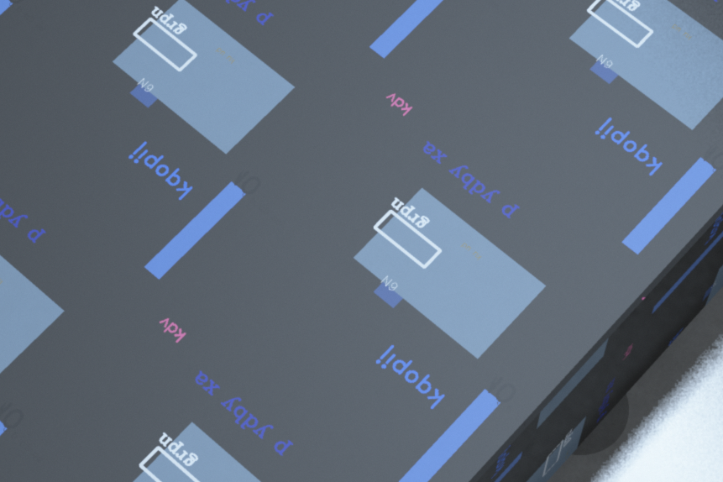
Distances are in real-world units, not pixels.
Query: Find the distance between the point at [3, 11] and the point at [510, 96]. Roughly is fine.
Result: 9 cm
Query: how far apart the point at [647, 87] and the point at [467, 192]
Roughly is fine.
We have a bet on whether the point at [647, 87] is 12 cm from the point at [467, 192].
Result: 4 cm
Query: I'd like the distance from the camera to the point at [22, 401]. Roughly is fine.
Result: 33 cm
